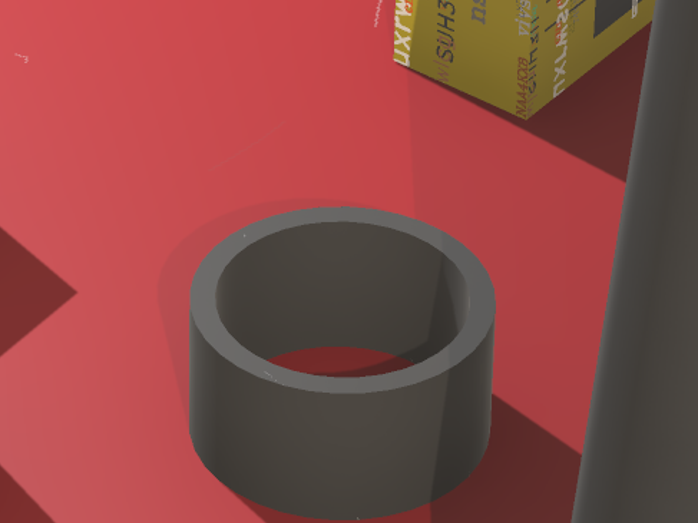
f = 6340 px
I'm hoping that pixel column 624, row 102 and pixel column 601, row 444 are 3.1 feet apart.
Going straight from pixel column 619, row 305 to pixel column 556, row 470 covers 1.3 feet.
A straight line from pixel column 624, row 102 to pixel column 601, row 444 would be 1.8 feet long.
